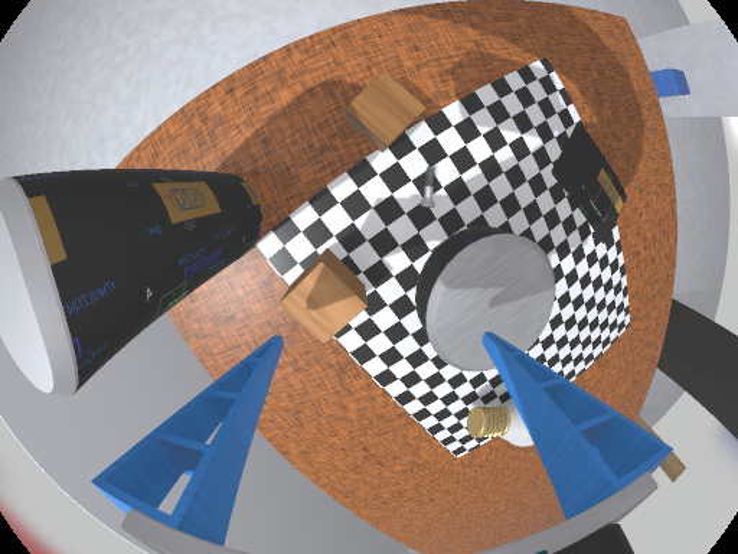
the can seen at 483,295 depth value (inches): 5.2
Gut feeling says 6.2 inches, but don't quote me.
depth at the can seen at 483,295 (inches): 5.2
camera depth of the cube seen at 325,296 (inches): 5.1
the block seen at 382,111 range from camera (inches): 4.3
